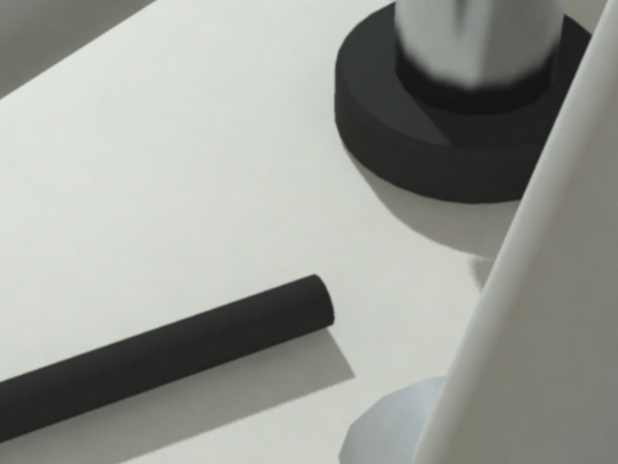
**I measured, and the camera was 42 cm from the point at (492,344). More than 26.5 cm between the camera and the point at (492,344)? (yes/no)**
Yes.

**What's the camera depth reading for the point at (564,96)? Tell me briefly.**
The camera is 74.3 cm from the point at (564,96).

